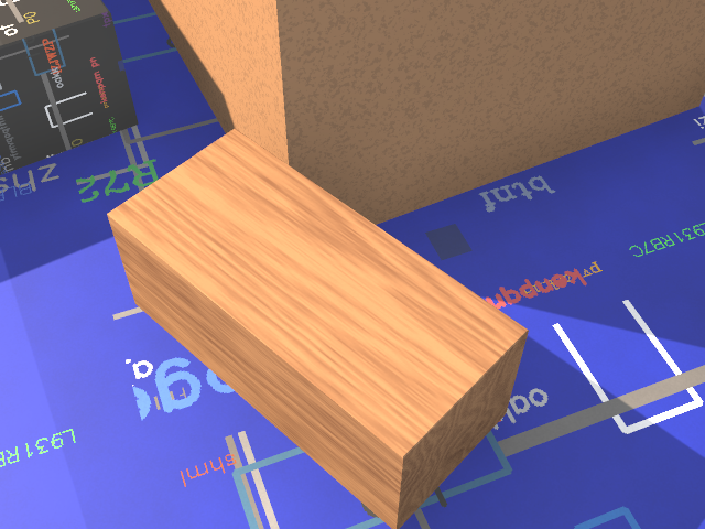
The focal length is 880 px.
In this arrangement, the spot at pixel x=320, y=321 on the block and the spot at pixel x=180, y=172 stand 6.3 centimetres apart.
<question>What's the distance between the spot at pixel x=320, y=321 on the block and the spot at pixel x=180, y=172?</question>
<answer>6.3 centimetres</answer>
